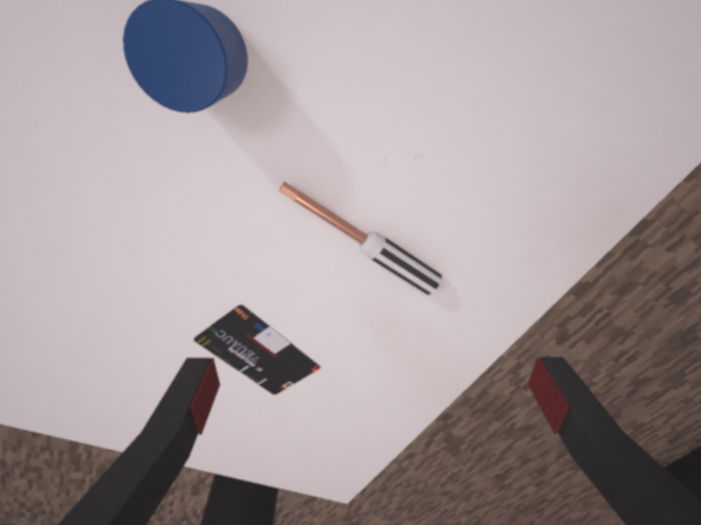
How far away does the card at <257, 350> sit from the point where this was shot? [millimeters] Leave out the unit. 279
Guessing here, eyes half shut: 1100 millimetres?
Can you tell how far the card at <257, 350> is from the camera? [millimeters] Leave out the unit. 279
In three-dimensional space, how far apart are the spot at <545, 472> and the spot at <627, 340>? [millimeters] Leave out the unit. 860
